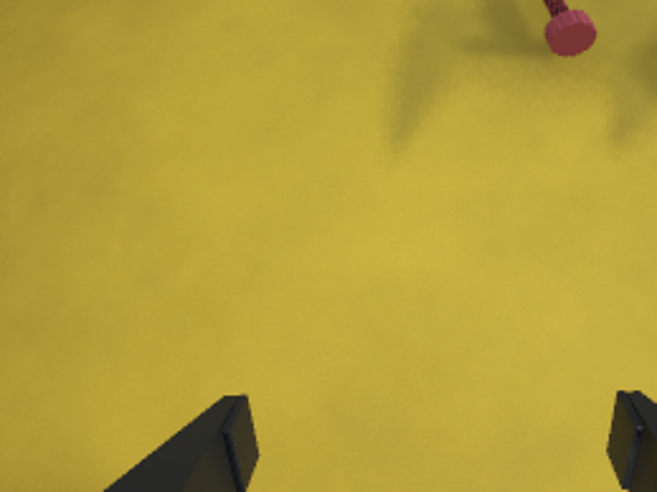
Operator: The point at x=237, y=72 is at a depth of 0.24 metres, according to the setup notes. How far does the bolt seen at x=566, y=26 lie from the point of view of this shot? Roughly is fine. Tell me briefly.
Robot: Depth: 0.21 metres.
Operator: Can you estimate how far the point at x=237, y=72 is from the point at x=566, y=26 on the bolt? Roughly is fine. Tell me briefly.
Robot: Straight line: 0.14 metres.
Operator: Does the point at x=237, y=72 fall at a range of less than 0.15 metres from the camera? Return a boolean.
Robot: False
